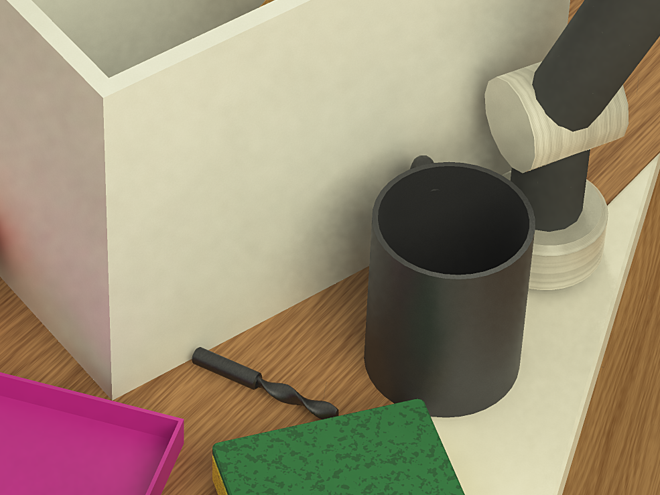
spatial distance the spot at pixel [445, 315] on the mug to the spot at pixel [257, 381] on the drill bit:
0.12 metres.
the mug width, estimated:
0.08 metres.
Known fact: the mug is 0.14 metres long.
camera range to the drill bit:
1.71 metres.
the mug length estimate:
0.14 metres.
